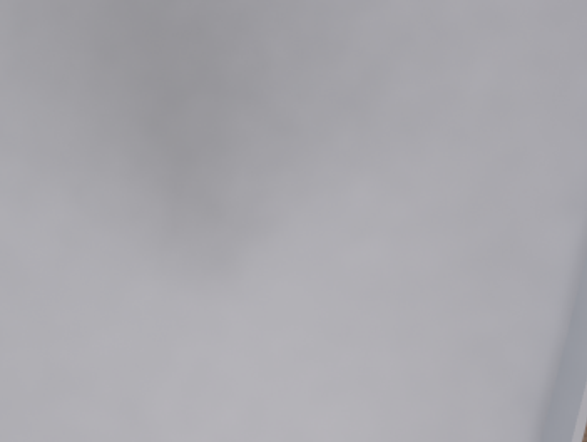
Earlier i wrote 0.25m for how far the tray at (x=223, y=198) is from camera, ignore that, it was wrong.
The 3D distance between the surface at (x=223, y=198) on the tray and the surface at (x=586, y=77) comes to 0.122m.
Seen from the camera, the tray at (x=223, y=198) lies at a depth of 0.194m.
